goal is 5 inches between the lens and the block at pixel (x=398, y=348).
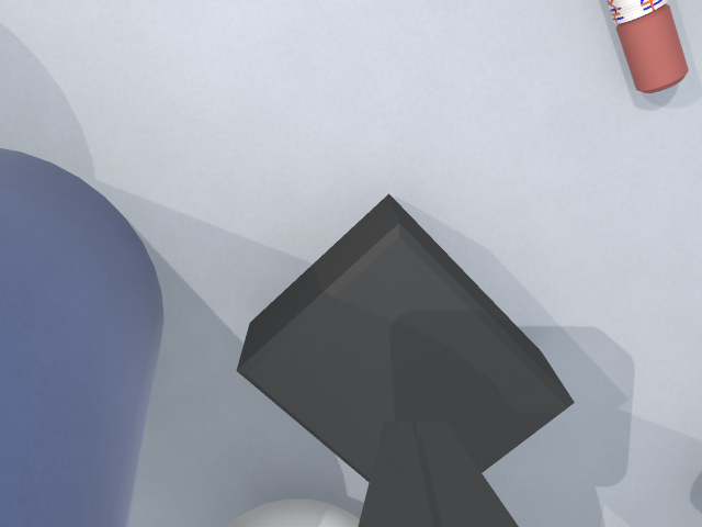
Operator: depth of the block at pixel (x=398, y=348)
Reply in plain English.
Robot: The block at pixel (x=398, y=348) sits 4 inches from the camera.
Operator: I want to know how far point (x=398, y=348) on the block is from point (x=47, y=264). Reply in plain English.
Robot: The distance from point (x=398, y=348) on the block to point (x=47, y=264) is 2 inches.
